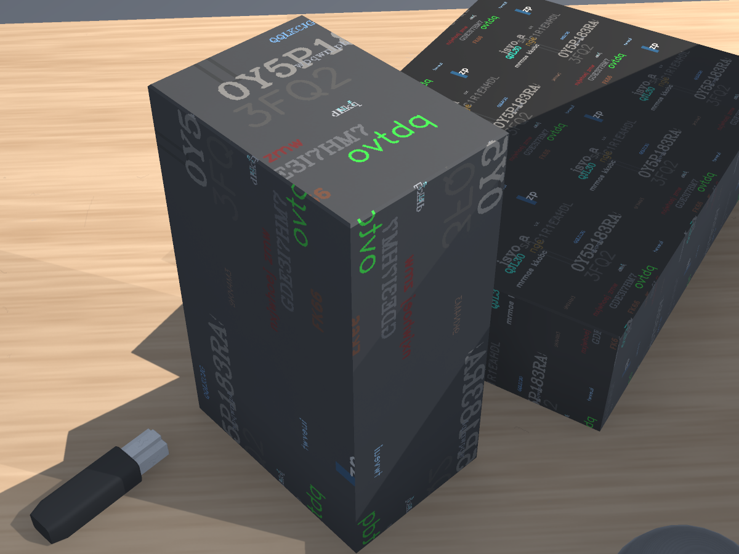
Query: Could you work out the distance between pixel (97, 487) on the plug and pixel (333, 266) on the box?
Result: 15.9 cm.
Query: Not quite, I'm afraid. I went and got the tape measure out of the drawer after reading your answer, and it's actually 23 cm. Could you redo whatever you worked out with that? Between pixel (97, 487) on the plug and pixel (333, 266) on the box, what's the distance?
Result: 23 cm.
